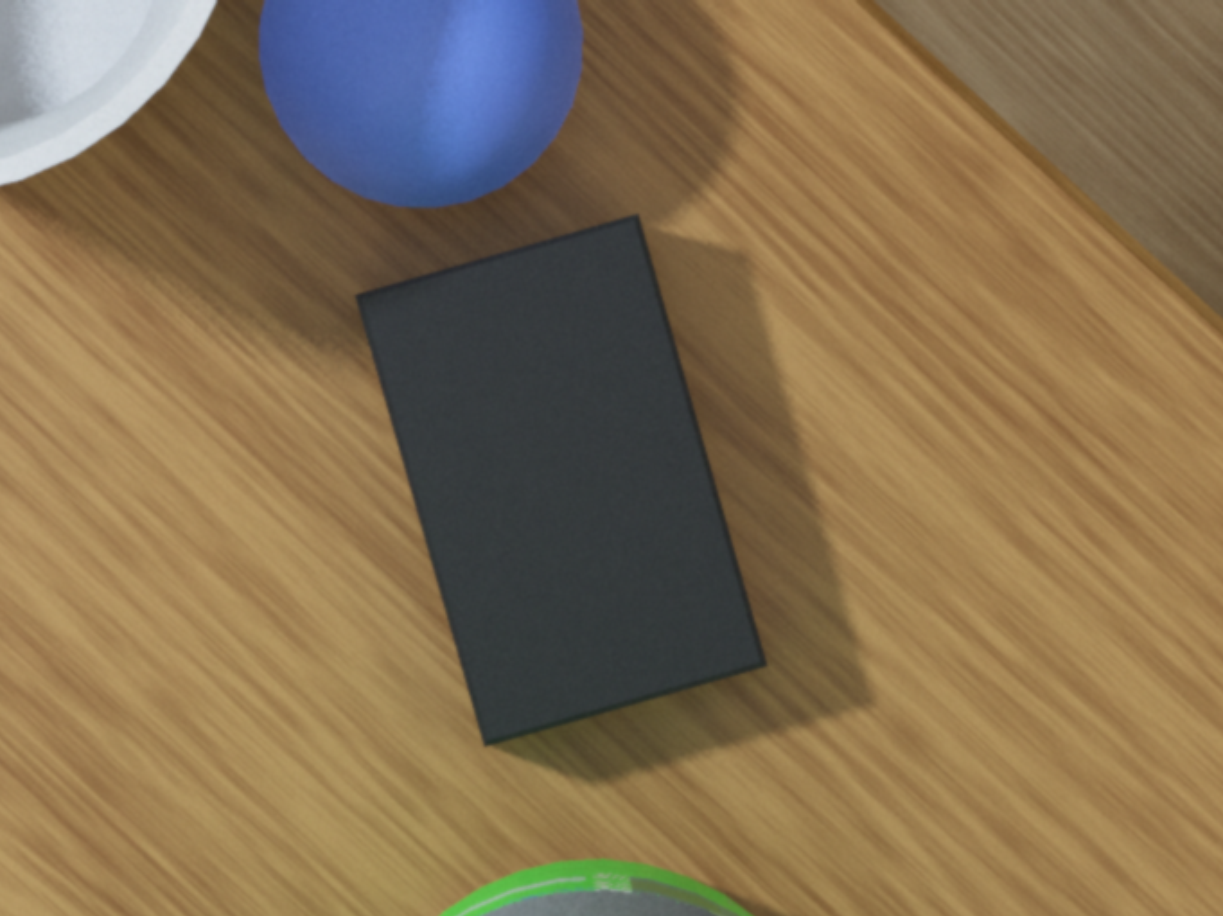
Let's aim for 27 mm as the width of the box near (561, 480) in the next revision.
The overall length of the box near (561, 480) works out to 62 mm.
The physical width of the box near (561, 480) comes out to 39 mm.
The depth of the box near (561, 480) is 801 mm.
